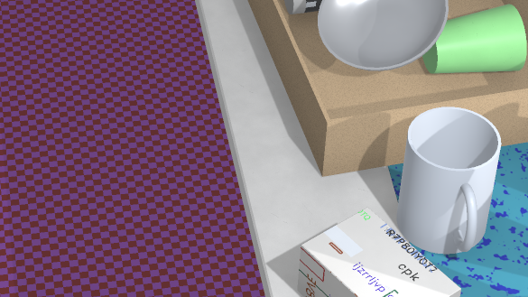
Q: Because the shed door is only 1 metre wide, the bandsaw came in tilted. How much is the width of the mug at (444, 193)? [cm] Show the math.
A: Distance from the camera ≈ 157.9 cm
Opposite edges: (402, 174), (493, 186)
Size in the image = √((493 − 402)² + (186 − 174)²) = 92 px
Focal length ≈ 1620 px
Physical size = distance from the camera × size in the image ÷ focal length = 157.9 × 92 ÷ 1620 = 9.0 cm
